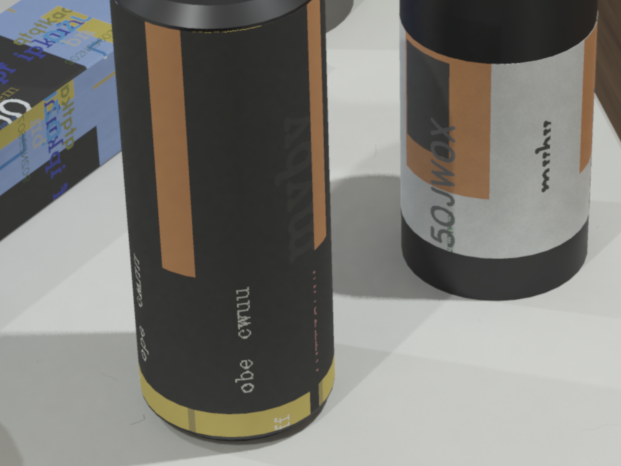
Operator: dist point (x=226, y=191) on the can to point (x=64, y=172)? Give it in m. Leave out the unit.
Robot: 0.155
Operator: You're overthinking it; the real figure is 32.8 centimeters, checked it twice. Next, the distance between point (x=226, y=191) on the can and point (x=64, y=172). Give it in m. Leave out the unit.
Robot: 0.328
